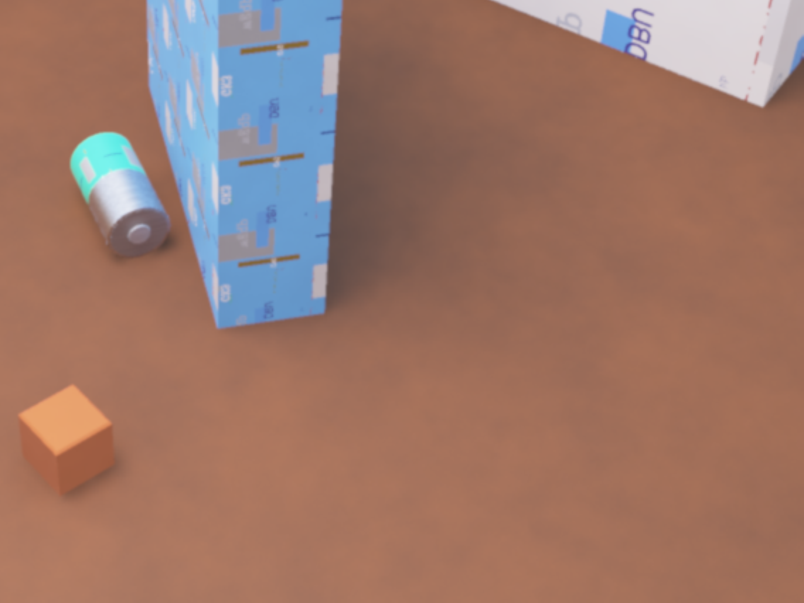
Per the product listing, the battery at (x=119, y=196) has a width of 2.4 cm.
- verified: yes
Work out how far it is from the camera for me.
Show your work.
Actual size ≈ 2.4 cm (from the question)
Edges: (91, 209), (147, 181)
Size in the image = √((147 - 91)² + (209 - 181)²) = 63 px
Focal length ≈ 1880 px
Depth = focal length · actual size / size in the image = 1880 · 2.4 / 63 = 71.6 cm
